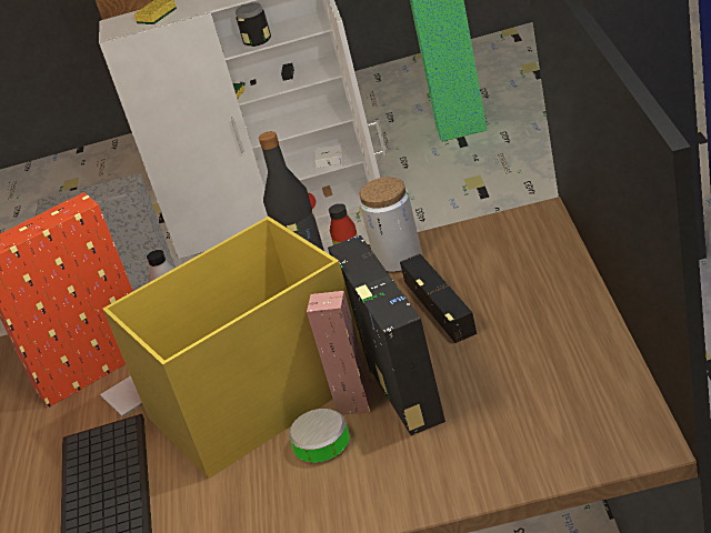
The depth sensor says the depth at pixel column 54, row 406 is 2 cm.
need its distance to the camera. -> Roughly 1.99 meters. The 2 cm figure must have the wrong number or unit.
